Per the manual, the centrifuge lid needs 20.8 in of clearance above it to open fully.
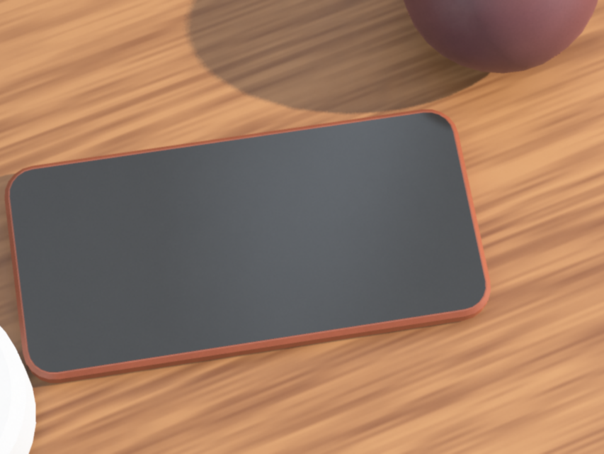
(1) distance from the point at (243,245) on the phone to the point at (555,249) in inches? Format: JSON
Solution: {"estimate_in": 4.3}
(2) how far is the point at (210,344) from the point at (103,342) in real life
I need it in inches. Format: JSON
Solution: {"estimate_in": 1.4}
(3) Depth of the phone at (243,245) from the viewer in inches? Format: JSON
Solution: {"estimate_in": 23.2}
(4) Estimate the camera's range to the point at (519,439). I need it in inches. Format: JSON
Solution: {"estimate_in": 22.7}
